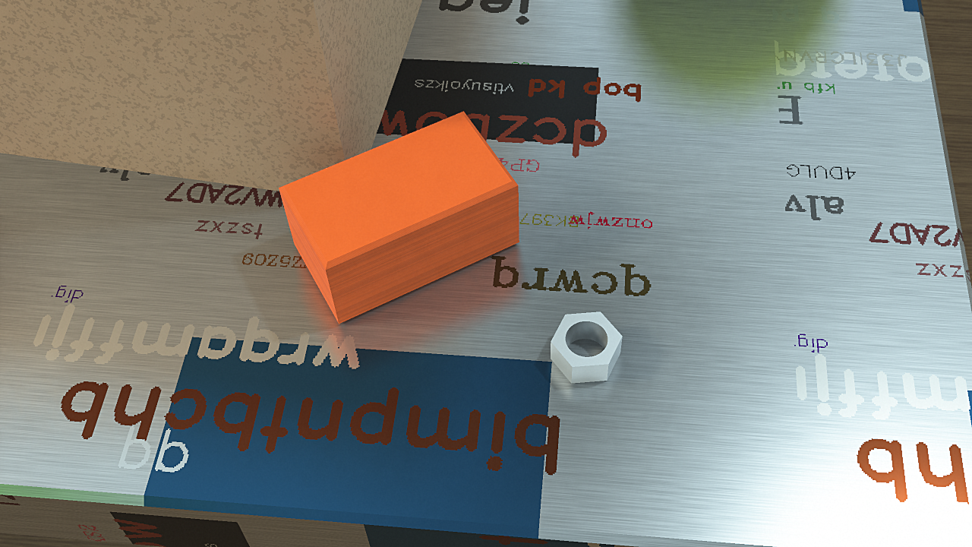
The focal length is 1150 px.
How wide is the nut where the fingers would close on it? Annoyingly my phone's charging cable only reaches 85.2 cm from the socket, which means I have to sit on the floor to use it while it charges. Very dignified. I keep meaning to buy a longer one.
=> 1.8 cm
